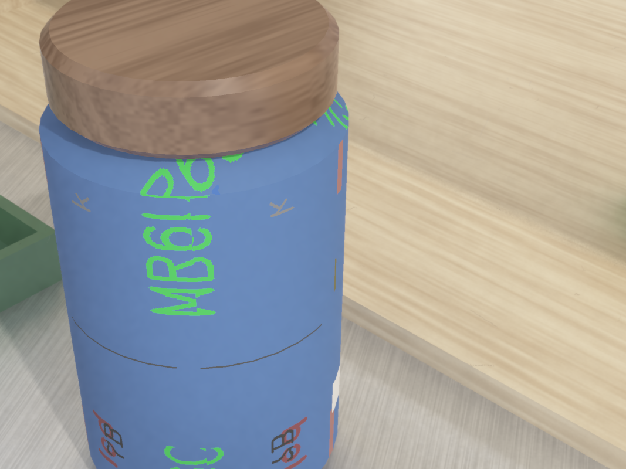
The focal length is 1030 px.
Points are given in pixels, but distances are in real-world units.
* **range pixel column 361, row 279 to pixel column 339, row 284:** 8 centimetres
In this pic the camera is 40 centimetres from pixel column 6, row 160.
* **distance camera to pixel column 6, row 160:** 40 centimetres
